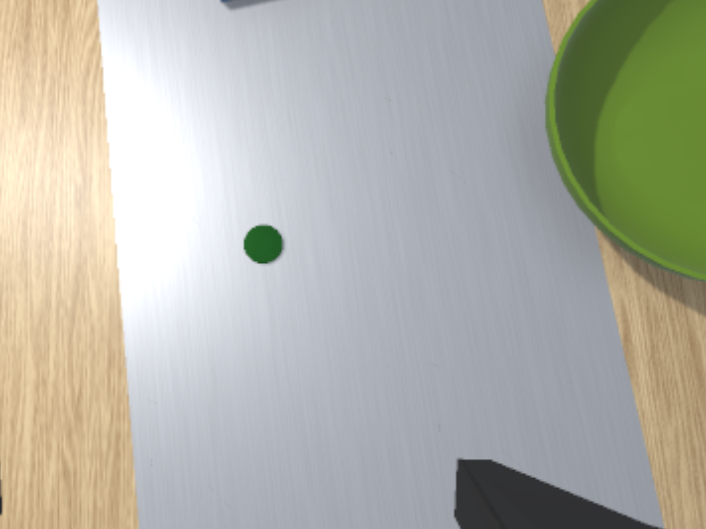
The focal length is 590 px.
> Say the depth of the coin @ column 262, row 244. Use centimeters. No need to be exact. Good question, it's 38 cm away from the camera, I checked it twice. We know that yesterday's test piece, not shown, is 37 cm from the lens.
38 cm.
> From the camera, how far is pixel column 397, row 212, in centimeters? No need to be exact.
About 39 cm.
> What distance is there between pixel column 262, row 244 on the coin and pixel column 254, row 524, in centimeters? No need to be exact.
About 17 cm.
